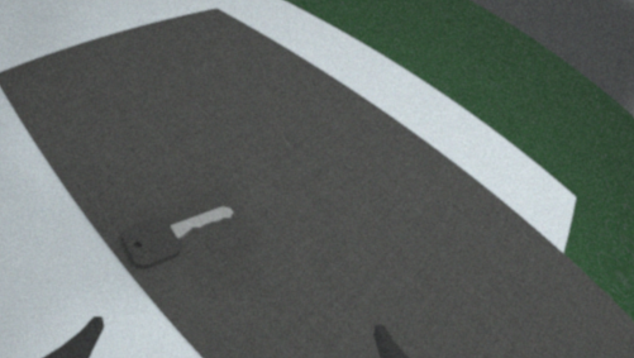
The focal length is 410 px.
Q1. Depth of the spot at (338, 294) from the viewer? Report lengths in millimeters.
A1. 191 mm

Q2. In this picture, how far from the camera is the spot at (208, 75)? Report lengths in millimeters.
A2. 291 mm

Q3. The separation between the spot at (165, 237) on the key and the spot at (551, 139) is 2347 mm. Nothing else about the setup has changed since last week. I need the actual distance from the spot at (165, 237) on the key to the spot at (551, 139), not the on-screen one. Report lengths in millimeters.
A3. 2347 mm

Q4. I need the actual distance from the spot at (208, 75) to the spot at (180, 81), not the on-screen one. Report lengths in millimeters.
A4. 24 mm

